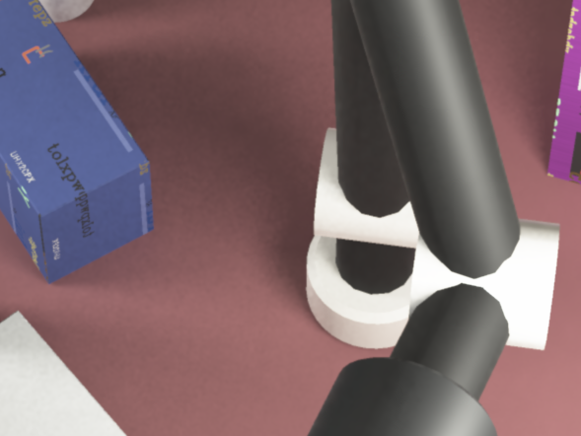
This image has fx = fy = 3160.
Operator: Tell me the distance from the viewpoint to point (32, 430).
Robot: approximately 1.52 m
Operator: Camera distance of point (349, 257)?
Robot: approximately 1.58 m
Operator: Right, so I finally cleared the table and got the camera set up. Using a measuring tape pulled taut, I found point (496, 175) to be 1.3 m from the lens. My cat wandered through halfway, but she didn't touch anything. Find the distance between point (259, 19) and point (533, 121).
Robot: approximately 0.16 m
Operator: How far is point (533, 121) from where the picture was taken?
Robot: approximately 1.71 m
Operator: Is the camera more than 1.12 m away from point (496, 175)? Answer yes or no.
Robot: yes
